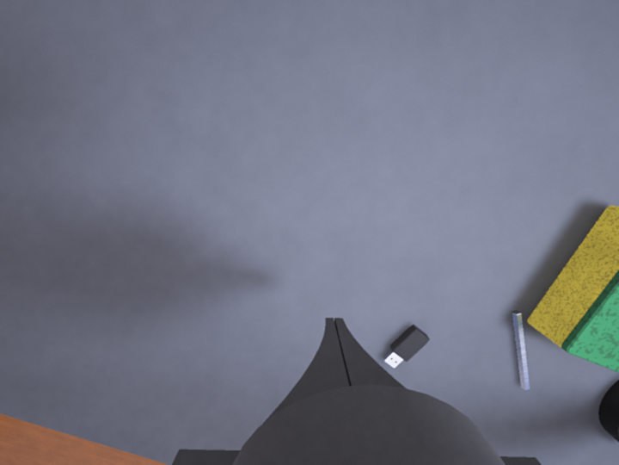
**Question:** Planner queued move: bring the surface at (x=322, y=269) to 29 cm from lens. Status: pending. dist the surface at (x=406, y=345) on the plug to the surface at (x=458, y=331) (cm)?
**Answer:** 4.9 cm

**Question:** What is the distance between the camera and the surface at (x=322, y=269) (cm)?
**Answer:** 21.8 cm

